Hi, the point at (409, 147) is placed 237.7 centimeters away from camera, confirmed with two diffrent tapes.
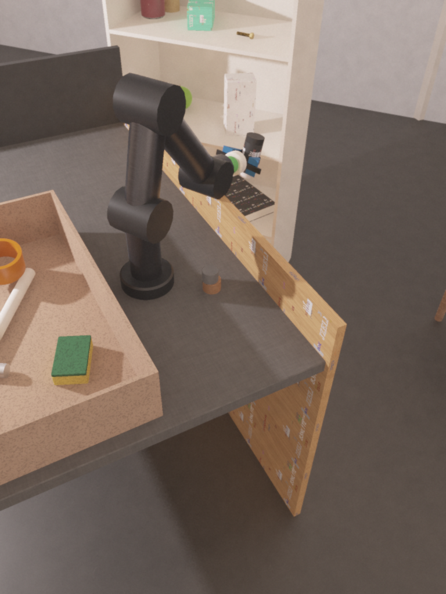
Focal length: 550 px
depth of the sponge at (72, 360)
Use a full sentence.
The range from the camera to the sponge at (72, 360) is 78.9 centimeters.
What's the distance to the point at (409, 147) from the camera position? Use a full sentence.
The distance between the lens and the point at (409, 147) is 237.7 centimeters.
